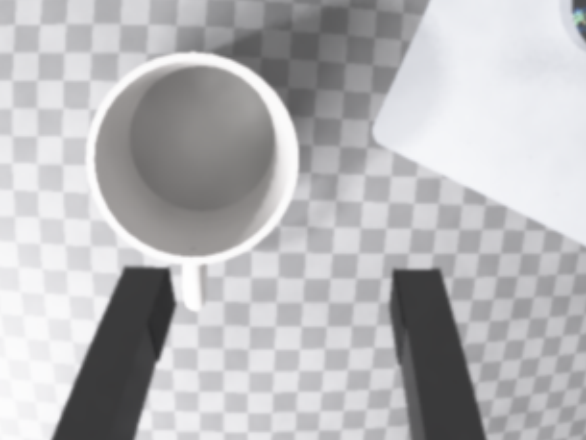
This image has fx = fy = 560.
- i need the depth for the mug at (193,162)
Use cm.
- Approximately 32.5 cm.
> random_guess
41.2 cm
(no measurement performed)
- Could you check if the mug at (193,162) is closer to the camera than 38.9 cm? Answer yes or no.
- Yes.
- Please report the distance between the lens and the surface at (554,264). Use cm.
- Approximately 37.4 cm.
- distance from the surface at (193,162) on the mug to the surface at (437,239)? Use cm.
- Approximately 16.2 cm.
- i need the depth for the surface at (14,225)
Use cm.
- Approximately 32.6 cm.
